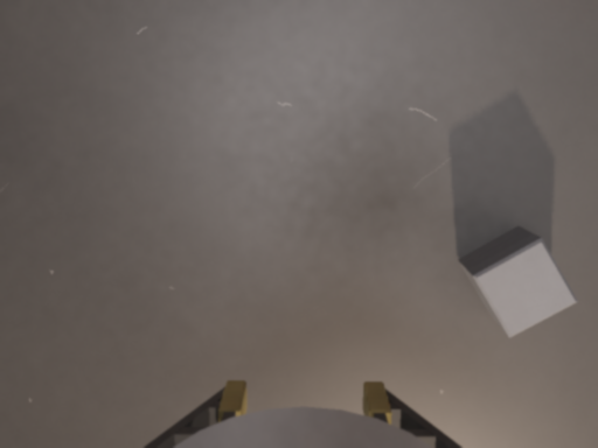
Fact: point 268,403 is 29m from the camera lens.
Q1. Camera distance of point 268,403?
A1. It looks closer to 0.266m, so I'd double-check that 29m.

